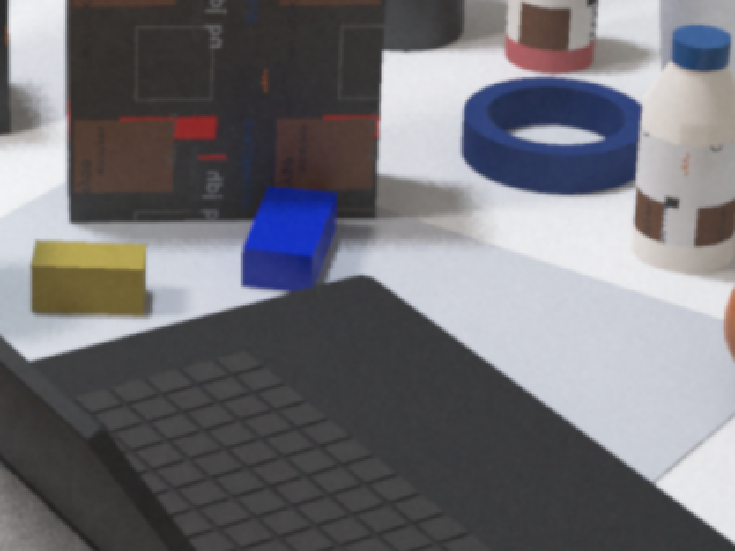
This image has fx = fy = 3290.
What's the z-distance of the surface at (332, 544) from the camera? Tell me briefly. It's roughly 1.41 m from the lens.
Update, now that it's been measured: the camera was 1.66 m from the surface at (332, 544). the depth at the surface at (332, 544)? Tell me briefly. Based on your figure, 1.66 m.
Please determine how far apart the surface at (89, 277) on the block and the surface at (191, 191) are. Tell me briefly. I get 0.14 m.
